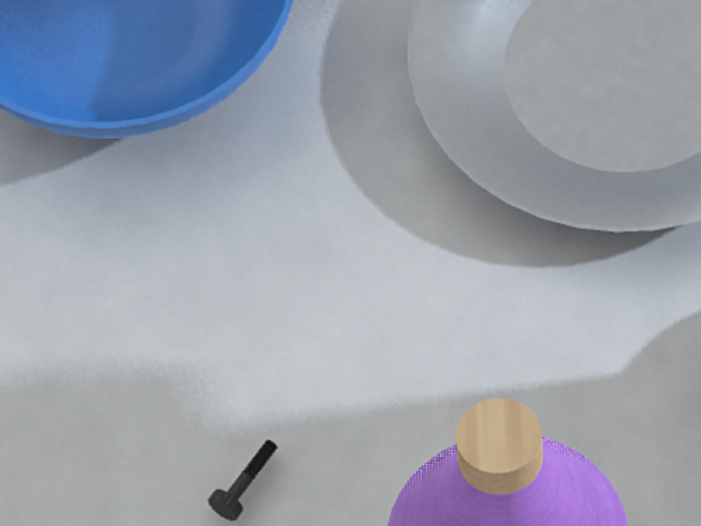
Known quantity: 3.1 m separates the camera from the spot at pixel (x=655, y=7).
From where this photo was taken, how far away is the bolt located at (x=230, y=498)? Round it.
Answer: 2.9 m
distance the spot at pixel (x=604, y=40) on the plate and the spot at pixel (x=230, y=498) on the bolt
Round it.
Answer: 0.4 m
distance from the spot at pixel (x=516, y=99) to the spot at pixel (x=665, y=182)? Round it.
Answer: 0.1 m
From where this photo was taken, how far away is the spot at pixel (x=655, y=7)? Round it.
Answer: 3.1 m
